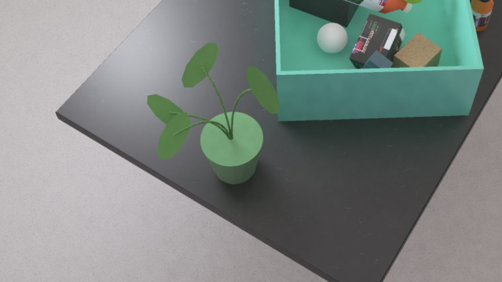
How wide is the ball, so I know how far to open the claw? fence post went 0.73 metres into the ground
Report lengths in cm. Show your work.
Distance from the camera ≈ 175.1 cm
Edges: (317, 38), (347, 38)
Size in pixels = 347 - 317 = 30 px
Focal length ≈ 810 px
Actual size = distance from the camera · size in pixels / focal length = 175.1 · 30 / 810 = 6.5 cm
